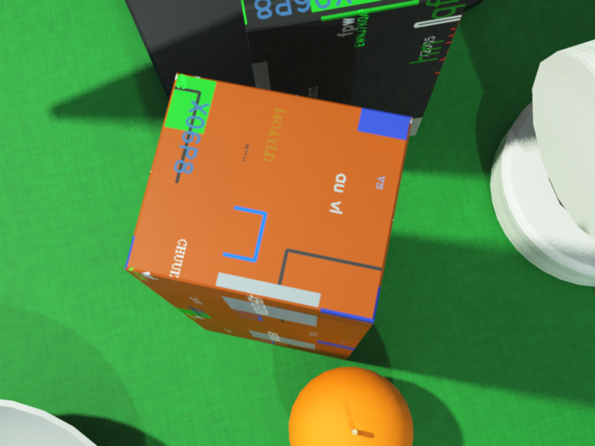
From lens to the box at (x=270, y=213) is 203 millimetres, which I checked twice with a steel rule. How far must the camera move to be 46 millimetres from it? 157 millimetres.
